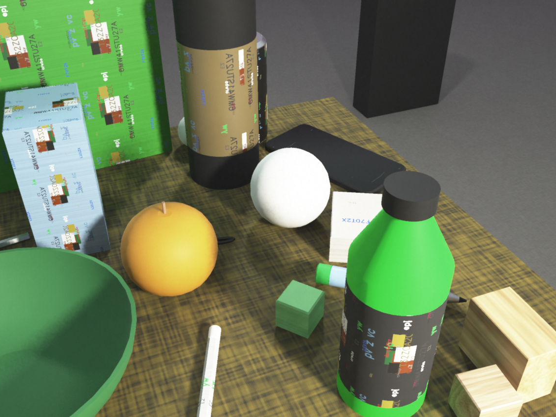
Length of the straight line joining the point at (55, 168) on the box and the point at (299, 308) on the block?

approx 225 mm

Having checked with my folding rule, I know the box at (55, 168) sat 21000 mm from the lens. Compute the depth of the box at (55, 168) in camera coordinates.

I think there's been a mix-up: it looks like 469 mm, not 21000 mm.

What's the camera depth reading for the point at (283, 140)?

Depth: 679 mm.

